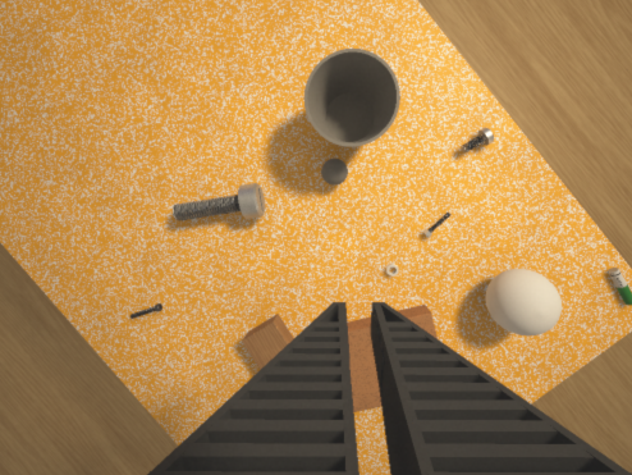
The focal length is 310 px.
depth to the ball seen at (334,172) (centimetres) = 32.9
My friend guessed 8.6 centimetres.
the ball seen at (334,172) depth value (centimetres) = 32.9
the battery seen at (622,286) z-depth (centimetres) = 33.8
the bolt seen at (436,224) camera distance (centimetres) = 35
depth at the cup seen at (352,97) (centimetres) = 34.1
